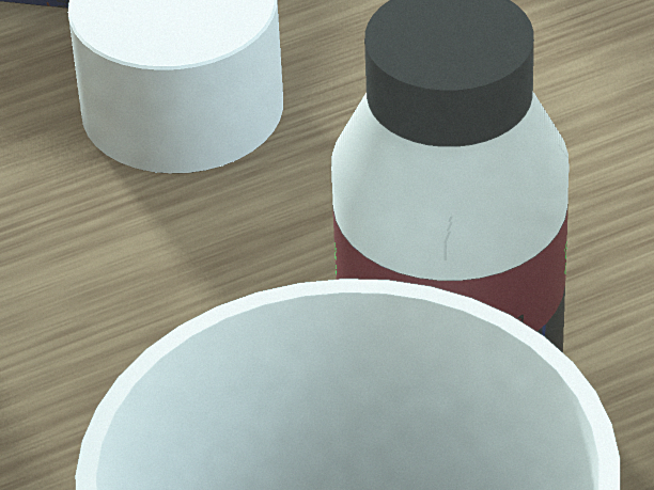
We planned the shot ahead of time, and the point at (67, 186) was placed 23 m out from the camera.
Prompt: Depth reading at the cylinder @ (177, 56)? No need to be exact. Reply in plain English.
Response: Maybe 22 inches.

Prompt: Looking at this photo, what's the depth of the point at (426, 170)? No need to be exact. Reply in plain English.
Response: 18 inches, roughly.

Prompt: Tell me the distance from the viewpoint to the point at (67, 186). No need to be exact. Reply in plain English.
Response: 23 m can't be right. It looks like about 23 inches.

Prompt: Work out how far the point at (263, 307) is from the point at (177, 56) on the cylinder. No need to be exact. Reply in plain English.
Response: 7 inches

